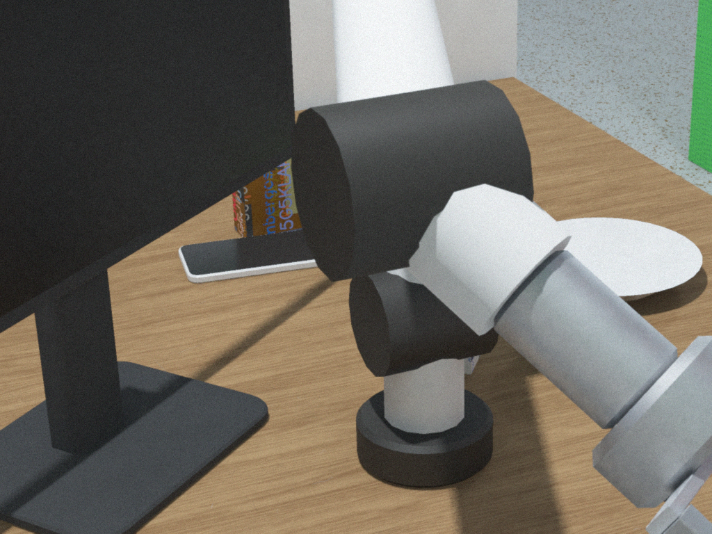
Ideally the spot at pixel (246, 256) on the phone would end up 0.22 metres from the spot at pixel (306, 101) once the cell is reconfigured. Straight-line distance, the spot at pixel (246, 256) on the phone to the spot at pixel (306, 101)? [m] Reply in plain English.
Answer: About 0.471 metres apart.
